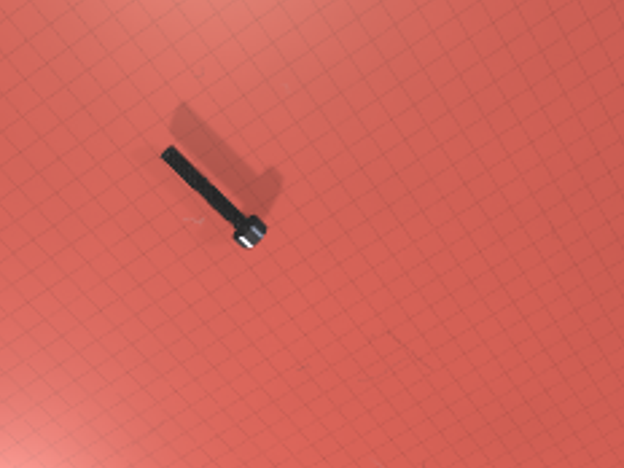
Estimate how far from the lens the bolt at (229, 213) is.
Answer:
33.5 cm.
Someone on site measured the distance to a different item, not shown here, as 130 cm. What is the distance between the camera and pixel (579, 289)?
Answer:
37.1 cm.
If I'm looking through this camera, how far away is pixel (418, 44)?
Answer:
32.3 cm.
